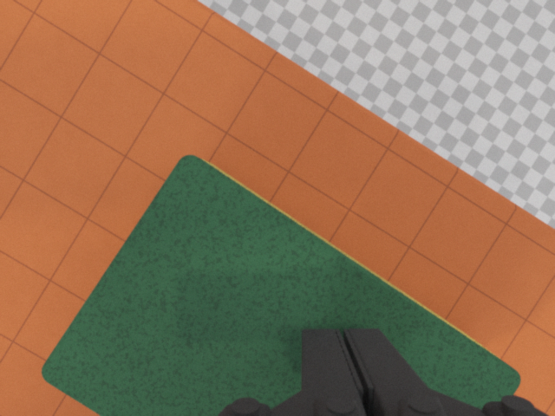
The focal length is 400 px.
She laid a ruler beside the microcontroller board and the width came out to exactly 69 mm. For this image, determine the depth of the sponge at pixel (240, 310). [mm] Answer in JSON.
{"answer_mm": 109}

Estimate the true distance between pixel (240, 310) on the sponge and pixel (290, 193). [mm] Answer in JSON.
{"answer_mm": 48}

